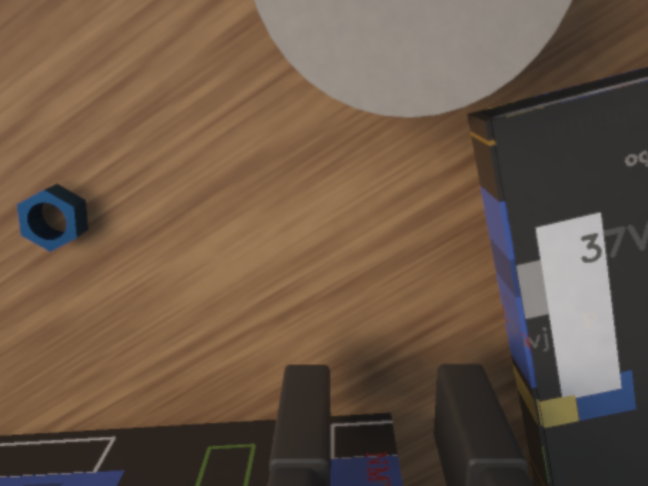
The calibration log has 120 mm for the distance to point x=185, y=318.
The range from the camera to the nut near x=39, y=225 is 111 mm.
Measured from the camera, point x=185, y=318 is 120 mm away.
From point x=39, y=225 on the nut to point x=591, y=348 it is 111 mm.
